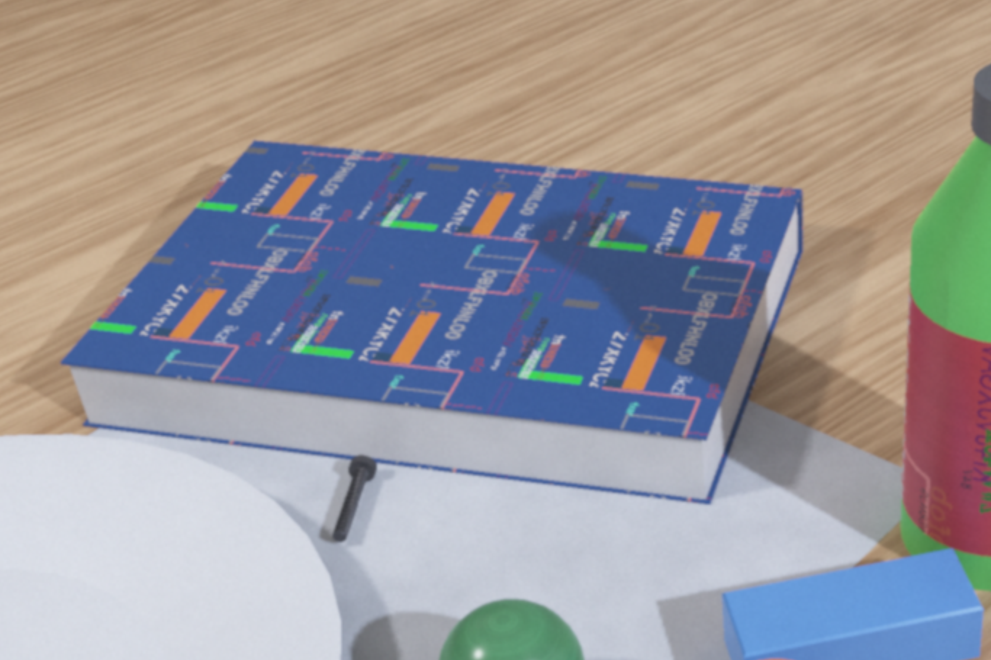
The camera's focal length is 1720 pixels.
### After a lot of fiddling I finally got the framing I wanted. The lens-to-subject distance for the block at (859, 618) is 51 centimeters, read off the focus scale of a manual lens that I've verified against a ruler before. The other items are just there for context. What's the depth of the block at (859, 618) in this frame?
51 centimeters.

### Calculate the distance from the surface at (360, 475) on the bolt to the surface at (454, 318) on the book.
Around 7 centimeters.

